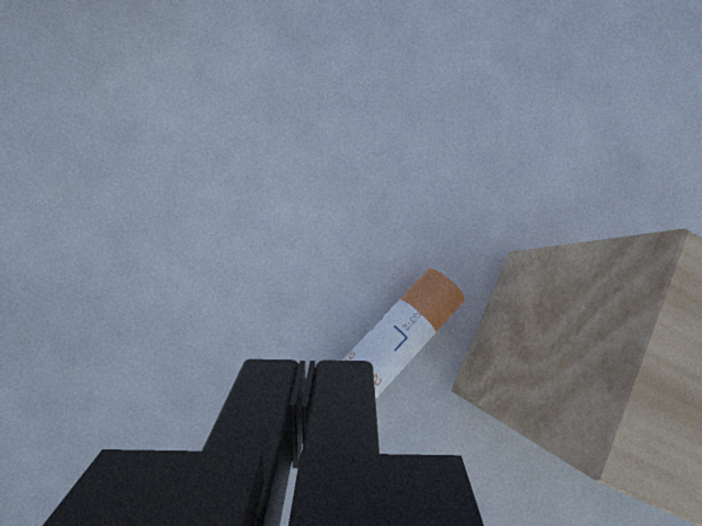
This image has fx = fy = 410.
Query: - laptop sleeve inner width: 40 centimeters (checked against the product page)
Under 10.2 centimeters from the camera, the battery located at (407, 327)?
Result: no
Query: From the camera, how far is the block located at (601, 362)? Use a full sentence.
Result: The distance from the camera to the block located at (601, 362) is 10.3 centimeters.
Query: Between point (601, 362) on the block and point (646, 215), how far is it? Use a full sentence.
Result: A string stretched from point (601, 362) on the block to point (646, 215) would measure 11.9 centimeters.
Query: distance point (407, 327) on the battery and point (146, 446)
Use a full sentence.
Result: The distance from point (407, 327) on the battery to point (146, 446) is 10.2 centimeters.
